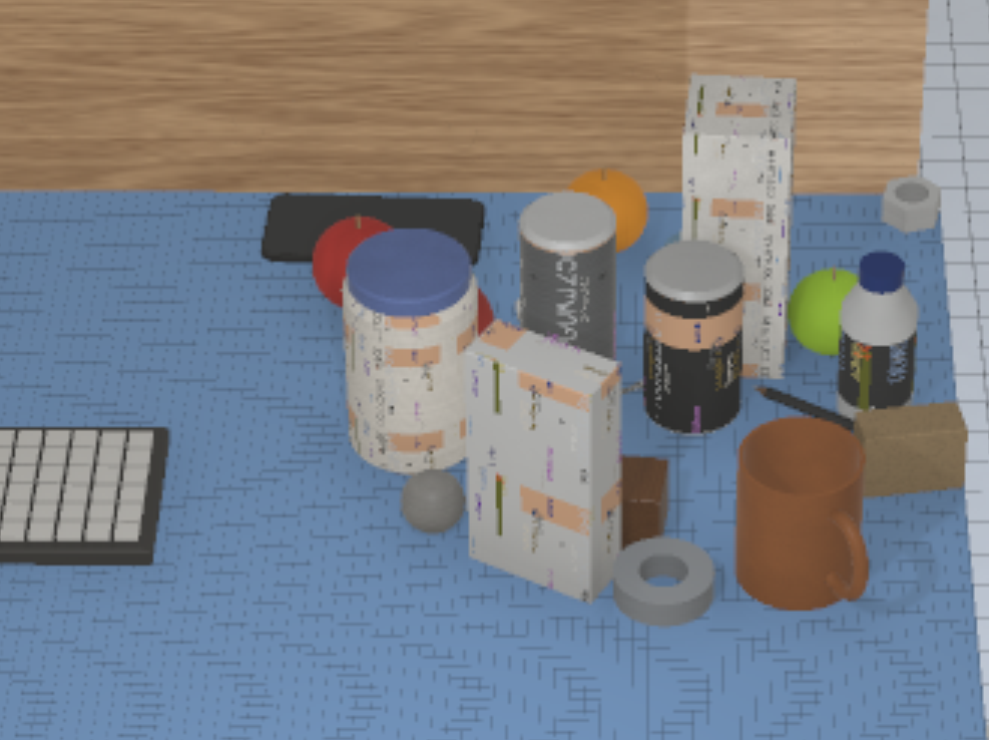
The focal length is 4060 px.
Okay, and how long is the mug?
0.12 m.
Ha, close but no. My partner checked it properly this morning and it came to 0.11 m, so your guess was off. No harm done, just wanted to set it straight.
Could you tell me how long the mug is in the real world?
0.11 m.
